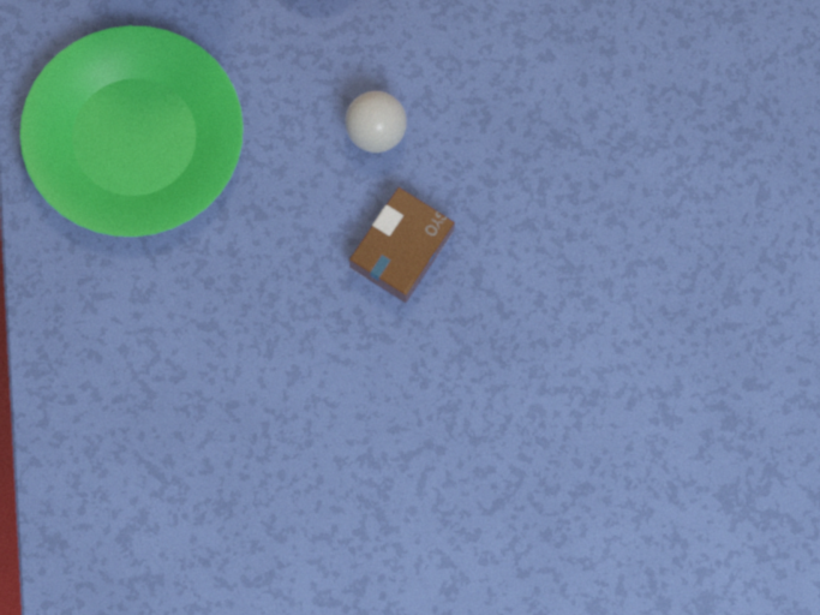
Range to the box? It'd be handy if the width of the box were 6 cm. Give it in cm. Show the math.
True span: about 5.0 cm
Opposite edges: (372, 224), (432, 264)
Apparent span = sqrt((432 - 372)^2 + (264 - 224)^2) = 72 px
Focal length: about 2610 px
Depth = focal length * true span / apparent span = 2610 * 5.0 / 72 = 181.2 cm
